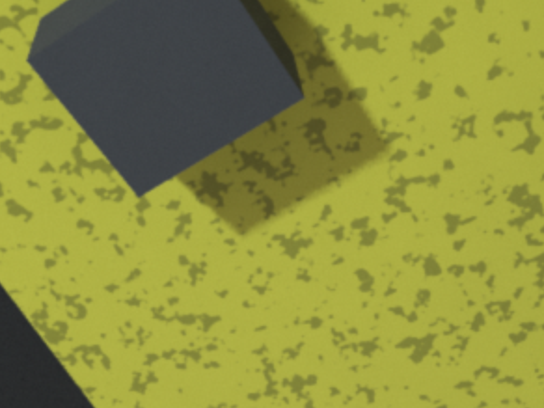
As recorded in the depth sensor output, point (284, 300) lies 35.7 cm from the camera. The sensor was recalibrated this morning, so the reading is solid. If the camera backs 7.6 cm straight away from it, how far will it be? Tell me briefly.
That comes to 43.3 cm.
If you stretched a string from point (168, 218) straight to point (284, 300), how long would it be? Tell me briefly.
It comes to 5.3 cm.
